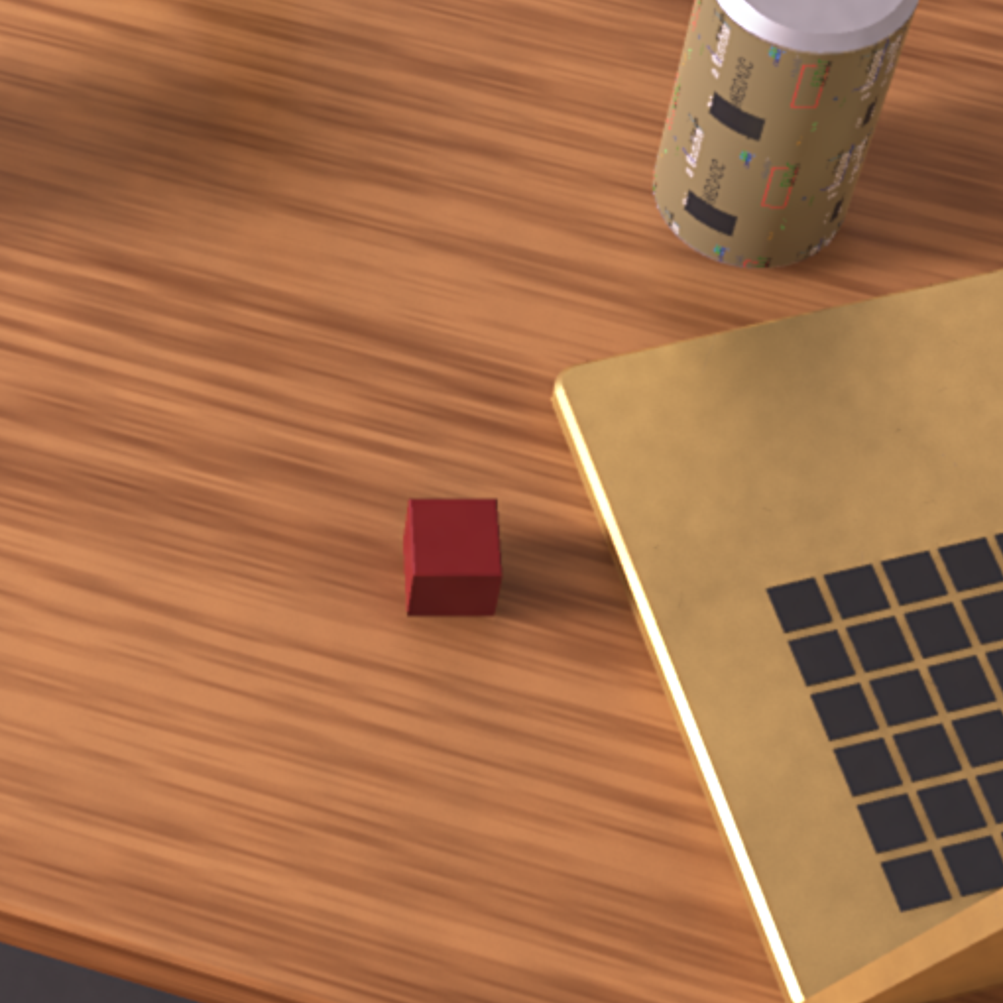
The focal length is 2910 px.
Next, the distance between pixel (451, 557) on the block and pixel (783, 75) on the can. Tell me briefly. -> It comes to 17.9 cm.
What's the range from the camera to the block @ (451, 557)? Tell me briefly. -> It's 89.5 cm away.
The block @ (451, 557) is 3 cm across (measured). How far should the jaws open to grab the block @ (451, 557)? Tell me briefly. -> 3 cm
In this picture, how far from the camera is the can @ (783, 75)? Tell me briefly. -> The camera is 90.2 cm from the can @ (783, 75).
